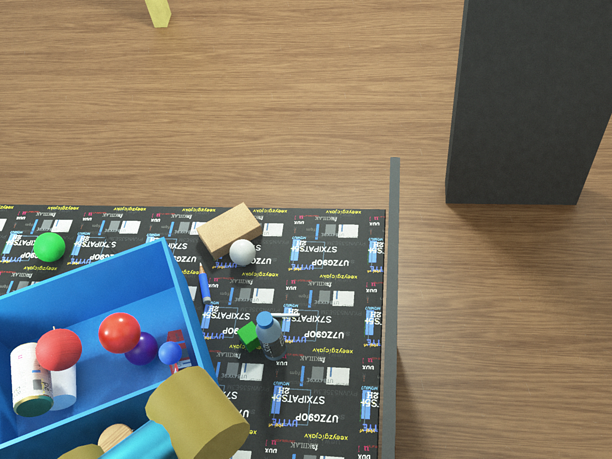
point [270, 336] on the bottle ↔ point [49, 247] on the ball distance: 1.9 feet.
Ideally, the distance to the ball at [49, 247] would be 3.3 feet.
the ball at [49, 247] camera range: 4.7 feet.
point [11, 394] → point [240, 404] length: 1.5 feet.
